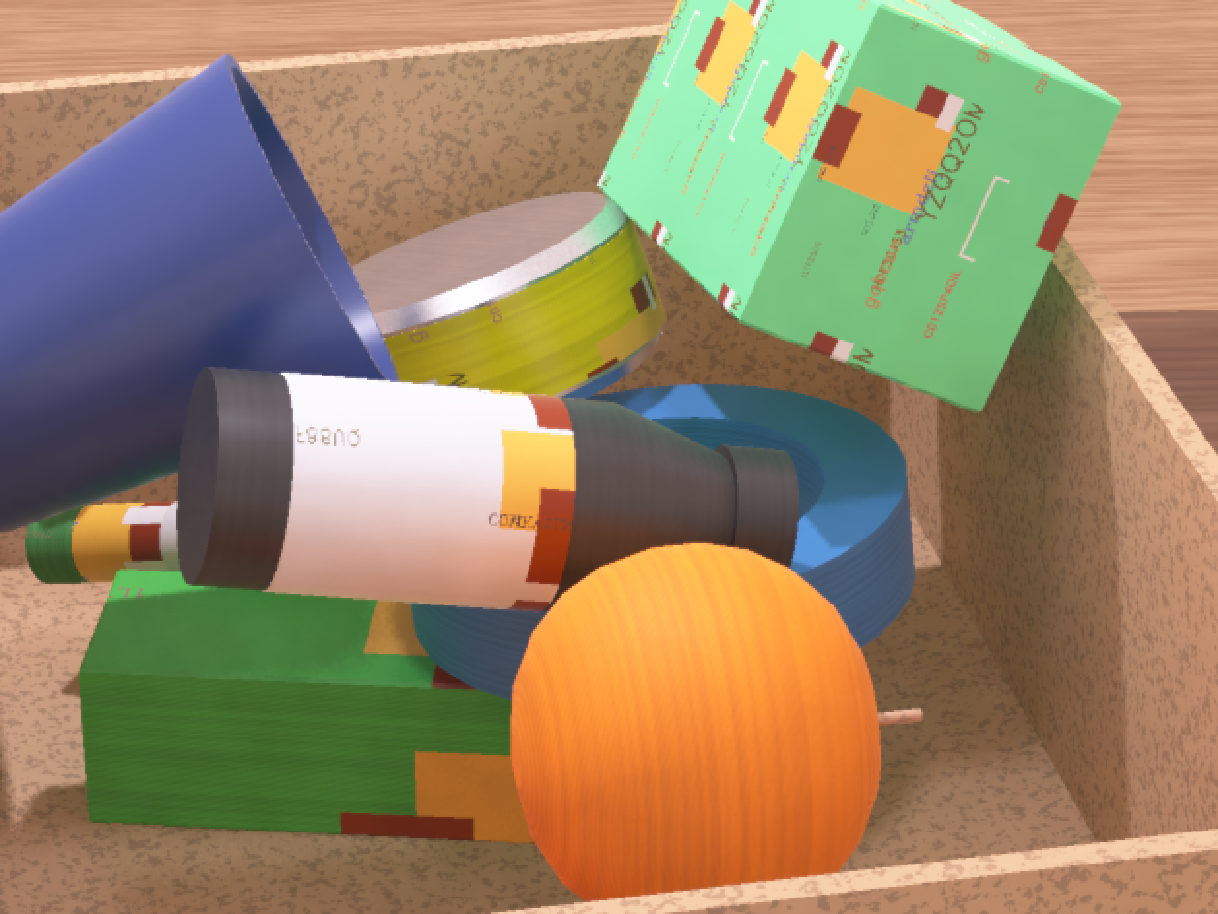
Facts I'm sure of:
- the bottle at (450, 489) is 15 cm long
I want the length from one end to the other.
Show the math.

True size ≈ 15.0 cm (given)
Answer: 15.0 cm
